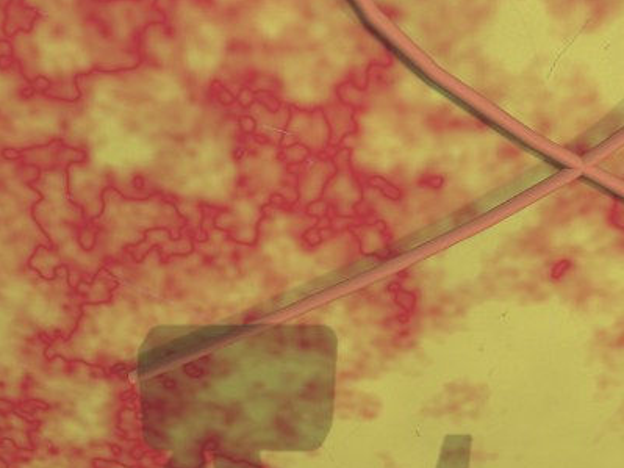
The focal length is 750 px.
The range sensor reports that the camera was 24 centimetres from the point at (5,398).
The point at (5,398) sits 24 centimetres from the camera.
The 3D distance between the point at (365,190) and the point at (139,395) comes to 9.9 centimetres.
